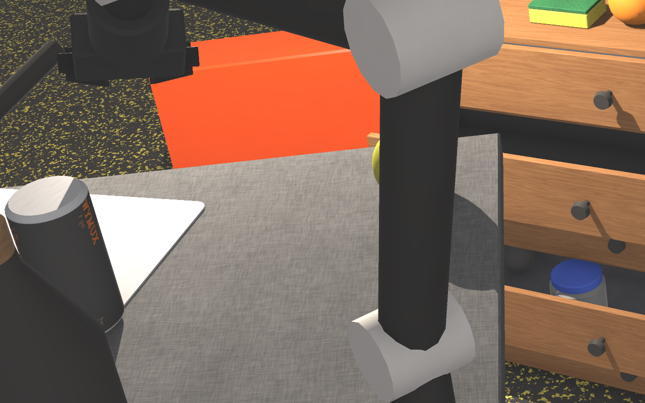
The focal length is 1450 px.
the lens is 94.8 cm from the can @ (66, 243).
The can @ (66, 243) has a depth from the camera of 94.8 cm.
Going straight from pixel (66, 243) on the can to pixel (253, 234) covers 17.1 cm.
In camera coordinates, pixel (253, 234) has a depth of 107.2 cm.
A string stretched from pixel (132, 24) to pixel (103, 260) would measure 17 cm.
